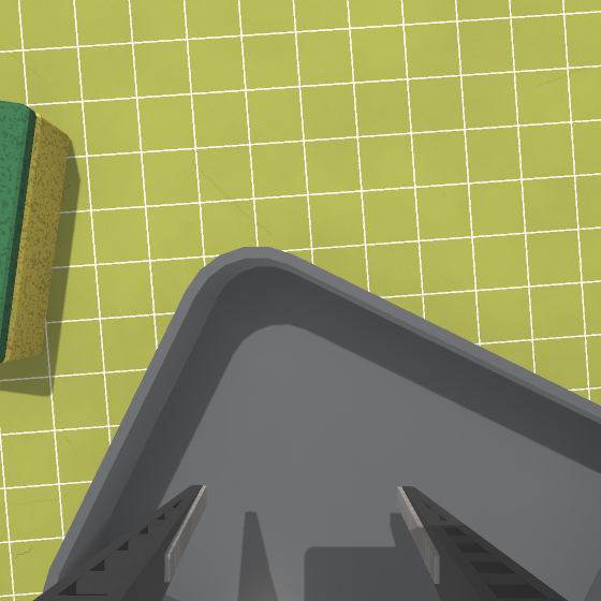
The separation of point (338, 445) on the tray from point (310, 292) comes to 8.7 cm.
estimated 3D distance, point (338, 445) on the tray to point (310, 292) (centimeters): 8.7
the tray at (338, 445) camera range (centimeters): 21.5
